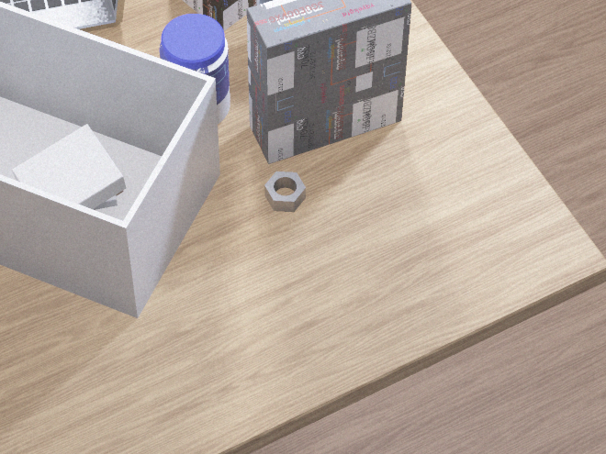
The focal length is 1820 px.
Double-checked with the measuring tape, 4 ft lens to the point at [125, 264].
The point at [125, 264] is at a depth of 4 ft.
